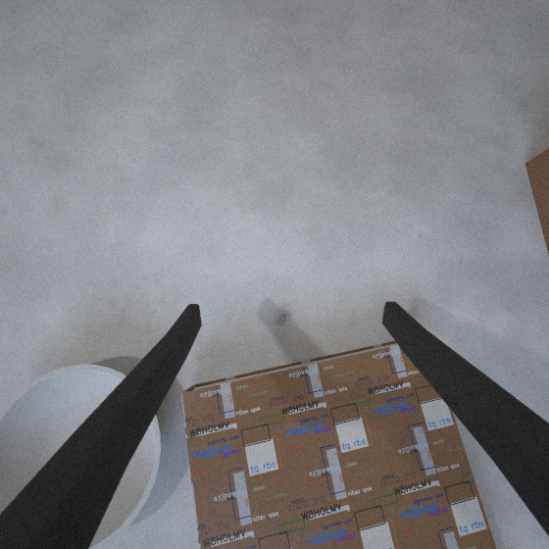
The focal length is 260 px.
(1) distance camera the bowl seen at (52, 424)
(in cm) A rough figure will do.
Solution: 17 centimeters
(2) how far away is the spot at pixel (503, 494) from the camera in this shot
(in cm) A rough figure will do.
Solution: 17 centimeters
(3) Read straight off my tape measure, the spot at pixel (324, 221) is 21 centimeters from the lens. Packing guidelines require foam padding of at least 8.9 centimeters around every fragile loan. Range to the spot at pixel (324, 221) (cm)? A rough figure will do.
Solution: 21 centimeters
